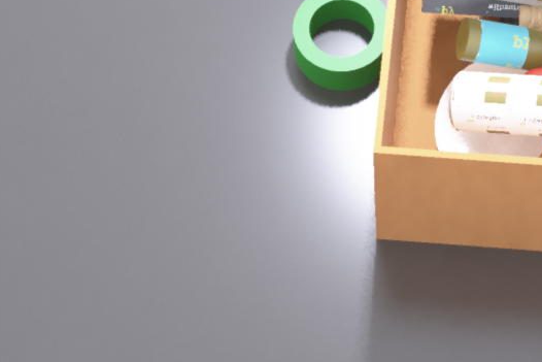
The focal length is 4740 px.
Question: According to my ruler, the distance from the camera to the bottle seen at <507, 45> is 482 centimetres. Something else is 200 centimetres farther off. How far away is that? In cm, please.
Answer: 682

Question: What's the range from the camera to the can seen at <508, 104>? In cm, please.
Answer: 476

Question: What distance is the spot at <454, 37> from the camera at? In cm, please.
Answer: 501

